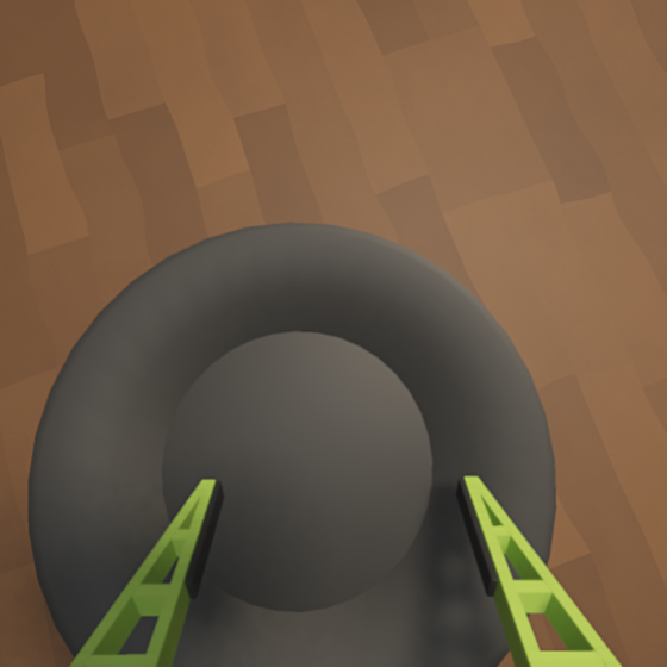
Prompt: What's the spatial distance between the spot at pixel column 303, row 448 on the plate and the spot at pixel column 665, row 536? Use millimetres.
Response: That's roughly 131 mm.

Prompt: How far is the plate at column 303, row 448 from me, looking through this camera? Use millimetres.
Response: About 148 mm.

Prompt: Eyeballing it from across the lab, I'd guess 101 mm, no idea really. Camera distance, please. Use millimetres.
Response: The depth is 148 mm.

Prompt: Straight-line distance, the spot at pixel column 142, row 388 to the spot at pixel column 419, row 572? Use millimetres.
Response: 111 mm or so.

